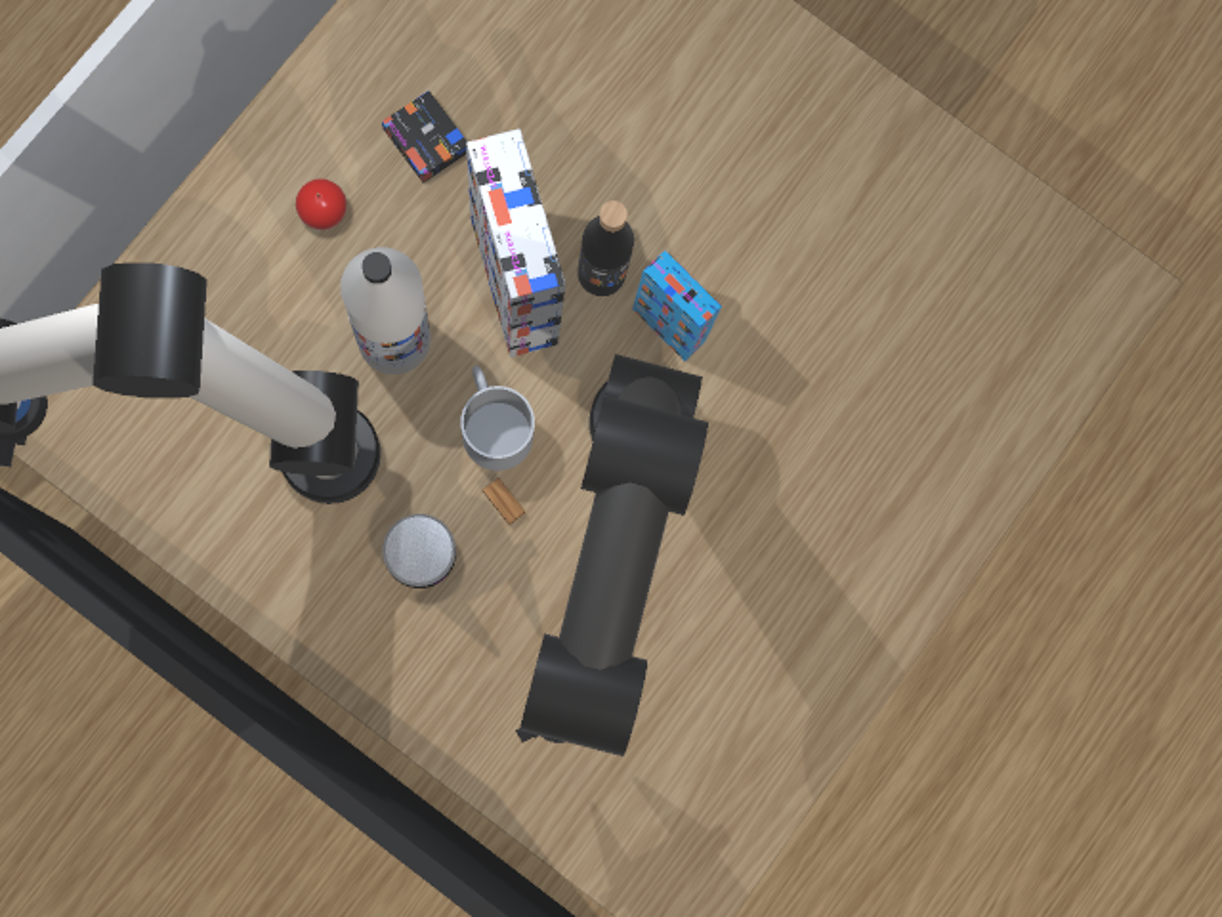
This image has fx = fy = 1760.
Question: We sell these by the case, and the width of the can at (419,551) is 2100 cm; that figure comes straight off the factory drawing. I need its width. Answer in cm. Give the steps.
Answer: 2100 cm can't be right, so I'll go by the picture.
Distance: about 204.9 cm
Opposite edges: (382, 551), (455, 551)
Size in the image = 455 - 382 = 73 px
Physical size = distance * size in the image / focal length = 204.9 * 73 / 1760 = 8.5 cm
